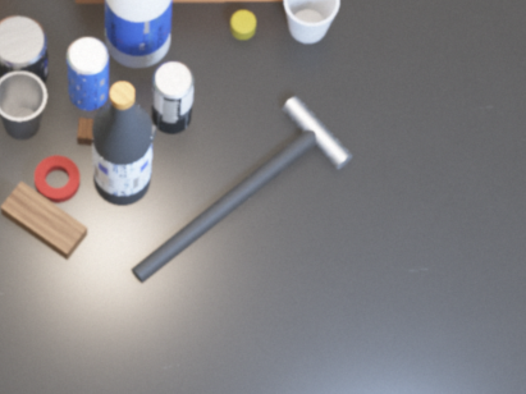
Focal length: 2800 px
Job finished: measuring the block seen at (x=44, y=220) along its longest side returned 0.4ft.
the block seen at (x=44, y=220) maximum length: 0.4ft.
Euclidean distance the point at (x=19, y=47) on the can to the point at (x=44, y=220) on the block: 0.8ft.
